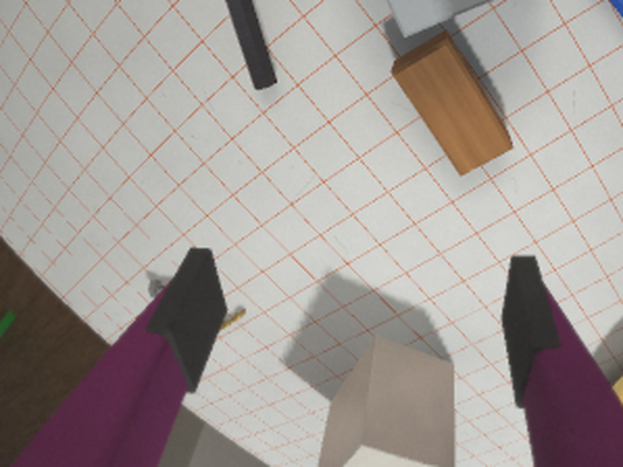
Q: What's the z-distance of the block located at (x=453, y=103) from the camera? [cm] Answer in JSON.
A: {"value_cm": 15}
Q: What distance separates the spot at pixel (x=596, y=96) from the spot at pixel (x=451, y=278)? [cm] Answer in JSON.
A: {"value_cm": 9}
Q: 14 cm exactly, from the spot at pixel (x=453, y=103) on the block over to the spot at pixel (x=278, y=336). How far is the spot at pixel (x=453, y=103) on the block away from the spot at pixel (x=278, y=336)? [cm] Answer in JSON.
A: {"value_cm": 14}
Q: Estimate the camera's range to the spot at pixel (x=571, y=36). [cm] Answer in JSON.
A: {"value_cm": 14}
